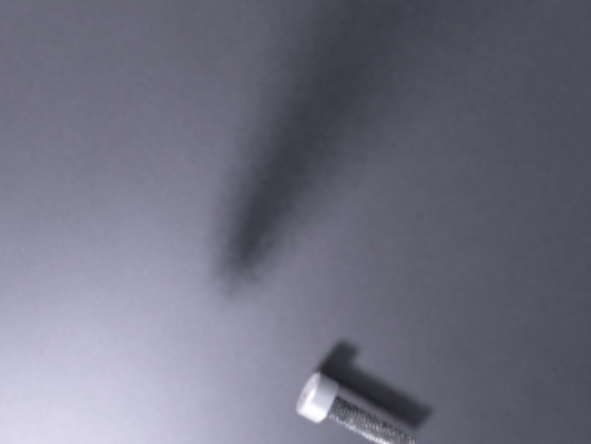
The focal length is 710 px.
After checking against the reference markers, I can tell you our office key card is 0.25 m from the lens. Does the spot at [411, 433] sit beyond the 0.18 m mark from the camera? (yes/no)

No

